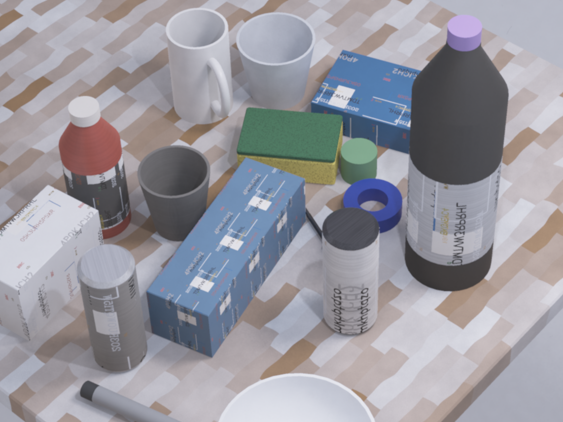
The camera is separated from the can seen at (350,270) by 4.9 feet.
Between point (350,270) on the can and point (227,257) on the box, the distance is 0.4 feet.
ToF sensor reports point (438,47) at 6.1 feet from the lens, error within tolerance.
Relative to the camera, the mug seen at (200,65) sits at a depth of 5.6 feet.
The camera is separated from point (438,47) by 6.1 feet.
